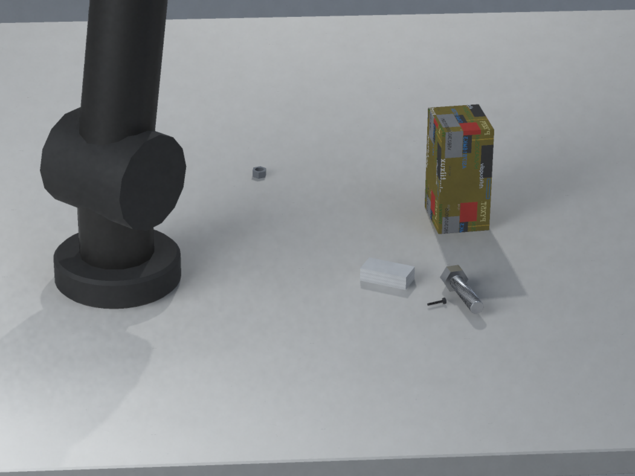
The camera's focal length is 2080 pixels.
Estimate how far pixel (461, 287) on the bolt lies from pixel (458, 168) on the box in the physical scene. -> 0.6 feet
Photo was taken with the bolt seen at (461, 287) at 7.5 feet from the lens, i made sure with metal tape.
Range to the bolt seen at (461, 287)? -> 7.5 feet
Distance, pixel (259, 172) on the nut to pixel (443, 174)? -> 0.9 feet
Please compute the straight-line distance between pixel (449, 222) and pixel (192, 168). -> 1.2 feet
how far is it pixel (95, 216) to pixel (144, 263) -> 0.3 feet
